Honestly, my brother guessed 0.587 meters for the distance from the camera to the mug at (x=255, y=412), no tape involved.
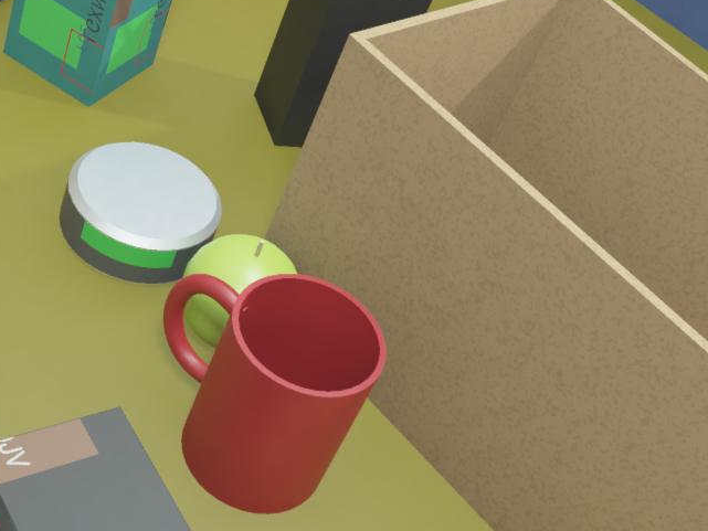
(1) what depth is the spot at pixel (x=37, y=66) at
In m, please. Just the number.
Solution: 0.76
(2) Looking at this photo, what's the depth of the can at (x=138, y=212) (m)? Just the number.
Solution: 0.657
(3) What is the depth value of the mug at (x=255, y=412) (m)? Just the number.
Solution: 0.547
